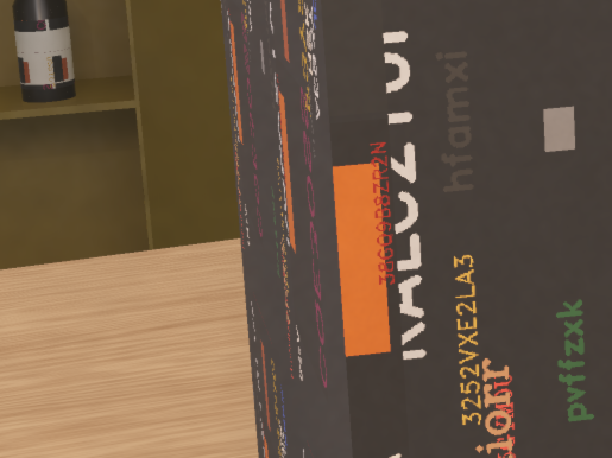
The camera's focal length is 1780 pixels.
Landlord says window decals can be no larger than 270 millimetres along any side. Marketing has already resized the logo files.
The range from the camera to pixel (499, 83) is 201 millimetres.
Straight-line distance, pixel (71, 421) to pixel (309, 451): 260 millimetres.
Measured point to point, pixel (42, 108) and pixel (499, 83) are 1823 millimetres apart.
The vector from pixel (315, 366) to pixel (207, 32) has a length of 1601 millimetres.
